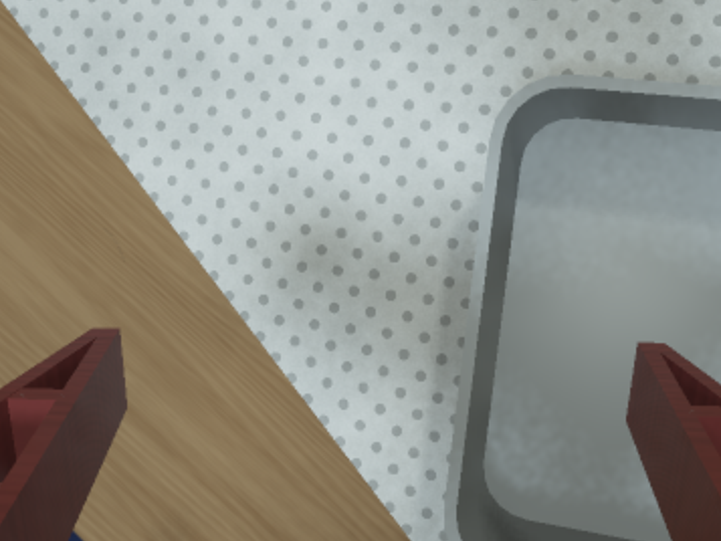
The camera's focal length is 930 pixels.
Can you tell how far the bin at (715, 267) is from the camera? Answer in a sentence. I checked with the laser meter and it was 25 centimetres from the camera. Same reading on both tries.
The bin at (715, 267) has a depth from the camera of 25 centimetres.

